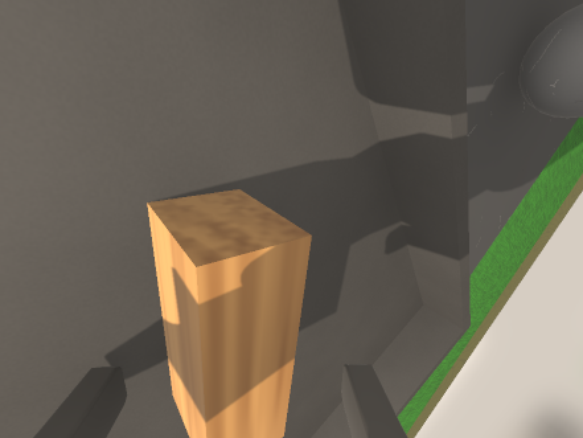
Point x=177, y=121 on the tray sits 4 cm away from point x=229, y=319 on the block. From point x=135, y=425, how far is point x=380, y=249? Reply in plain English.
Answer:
The straight-line distance between point x=135, y=425 and point x=380, y=249 is 10.6 cm.
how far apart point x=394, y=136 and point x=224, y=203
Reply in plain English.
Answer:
The straight-line distance between point x=394, y=136 and point x=224, y=203 is 5.8 cm.
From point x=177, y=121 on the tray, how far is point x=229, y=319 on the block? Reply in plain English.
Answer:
Point x=177, y=121 on the tray and point x=229, y=319 on the block are 4 cm apart.
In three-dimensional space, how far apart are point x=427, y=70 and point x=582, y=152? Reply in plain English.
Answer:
A straight line from point x=427, y=70 to point x=582, y=152 would be 31.8 cm long.
